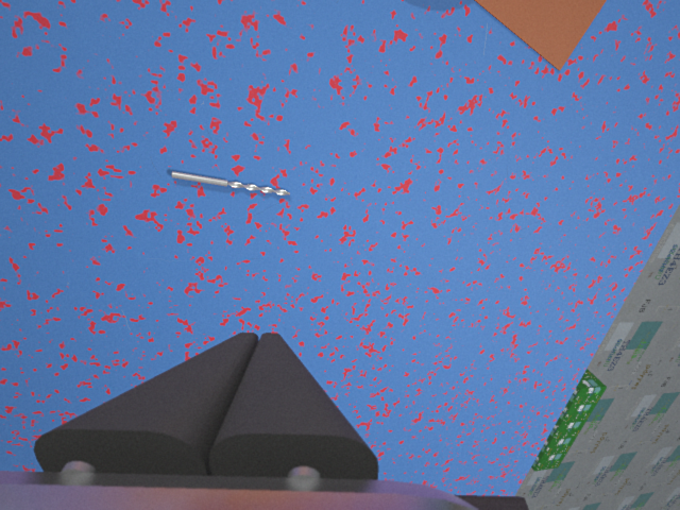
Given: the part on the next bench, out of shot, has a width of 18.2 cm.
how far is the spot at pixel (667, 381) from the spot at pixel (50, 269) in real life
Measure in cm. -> 221 cm.
